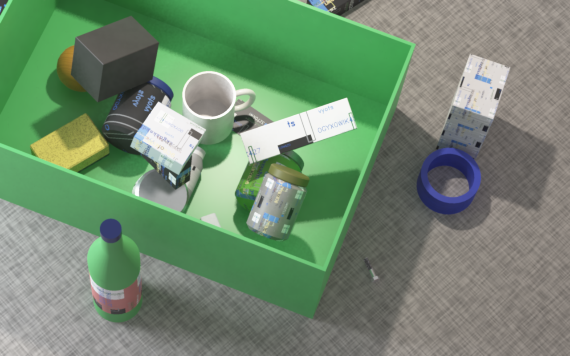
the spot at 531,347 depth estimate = 7.7 feet
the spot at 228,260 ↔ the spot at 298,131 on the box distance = 0.8 feet
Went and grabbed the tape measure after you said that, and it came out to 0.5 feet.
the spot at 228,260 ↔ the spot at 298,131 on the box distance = 0.5 feet
